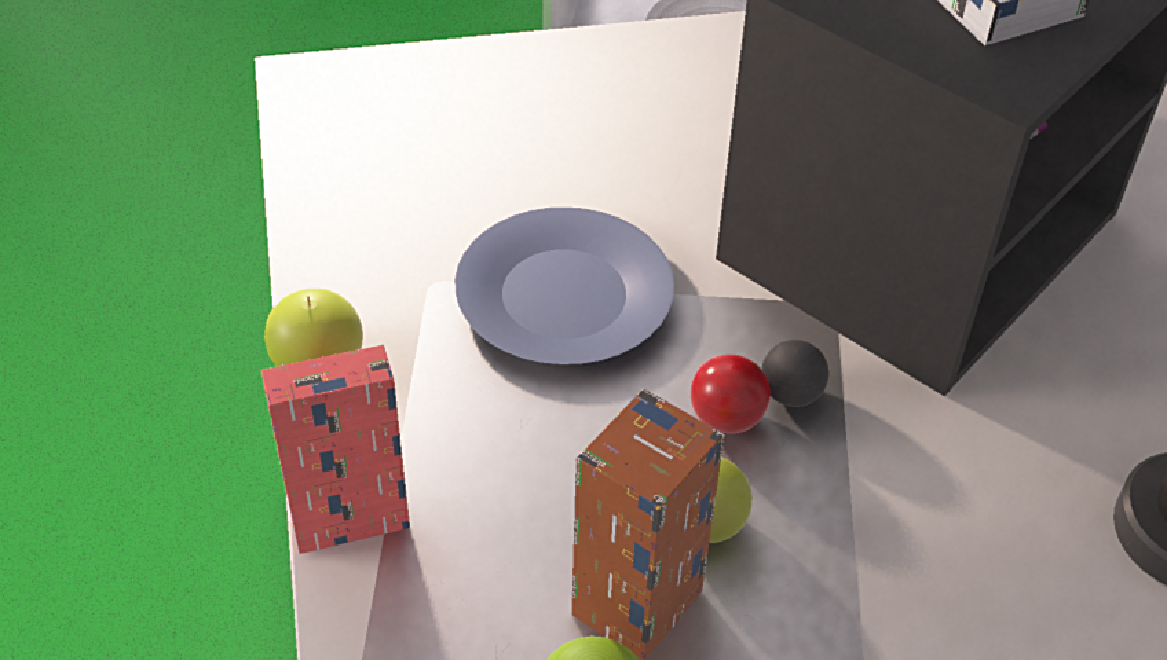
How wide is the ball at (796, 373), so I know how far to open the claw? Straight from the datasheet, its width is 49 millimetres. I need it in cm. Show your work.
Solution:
Real size: about 4.9 cm (your figure)
There's nothing to calculate: the width is 4.9 cm.
